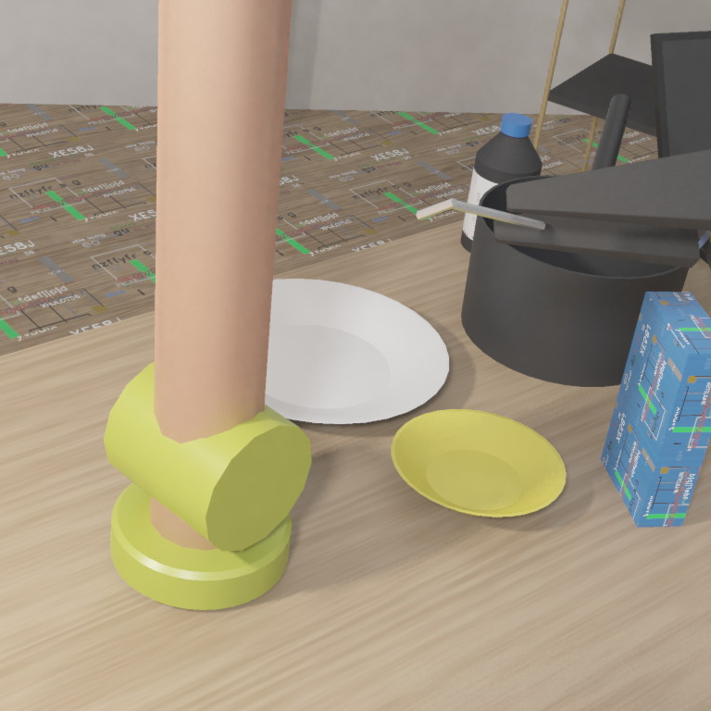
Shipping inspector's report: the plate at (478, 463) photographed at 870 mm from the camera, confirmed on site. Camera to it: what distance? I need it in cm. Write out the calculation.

Distance from the camera ≈ 87.0 cm (given)
There's nothing to calculate: the depth is 87.0 cm.
